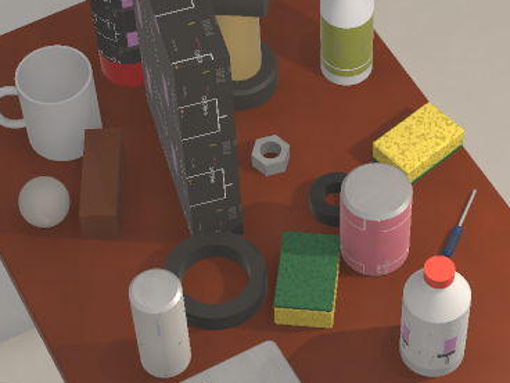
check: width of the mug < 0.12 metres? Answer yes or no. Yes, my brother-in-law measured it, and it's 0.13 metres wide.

No.

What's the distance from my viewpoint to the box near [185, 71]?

The camera is 1.94 metres from the box near [185, 71].

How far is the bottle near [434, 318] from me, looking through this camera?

1.99 metres.

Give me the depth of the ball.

The depth is 2.21 metres.

